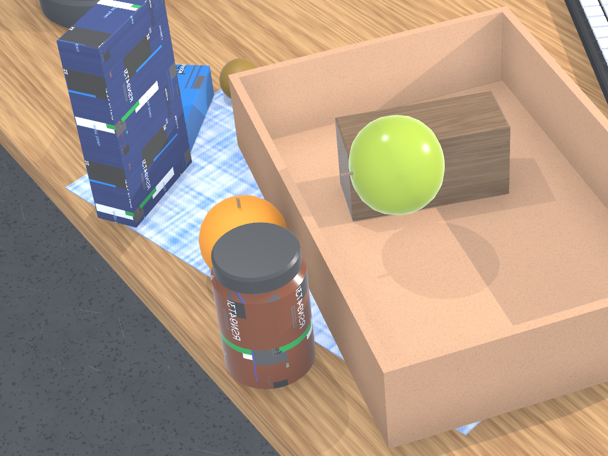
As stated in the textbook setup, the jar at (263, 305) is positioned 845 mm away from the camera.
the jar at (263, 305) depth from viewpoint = 845 mm.
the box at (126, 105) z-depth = 986 mm.
